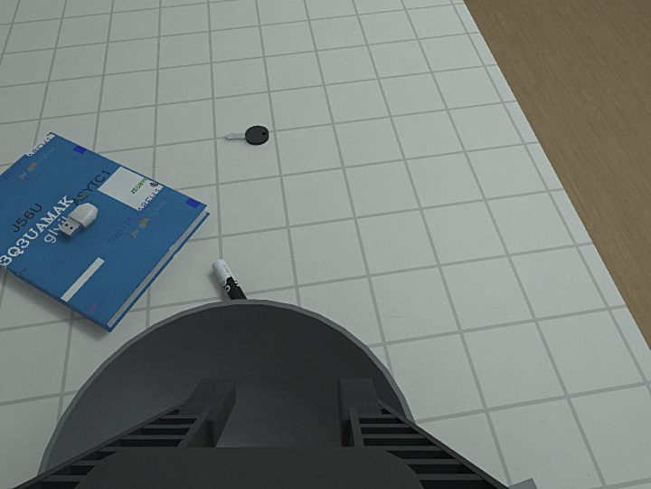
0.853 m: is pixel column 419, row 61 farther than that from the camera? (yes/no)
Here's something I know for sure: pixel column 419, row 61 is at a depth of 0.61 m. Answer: no
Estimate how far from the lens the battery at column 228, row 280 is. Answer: It's 0.435 m away.
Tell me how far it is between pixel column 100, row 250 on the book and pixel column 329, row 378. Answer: I get 0.244 m.
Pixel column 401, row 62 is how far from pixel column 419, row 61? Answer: Straight line: 0.022 m.
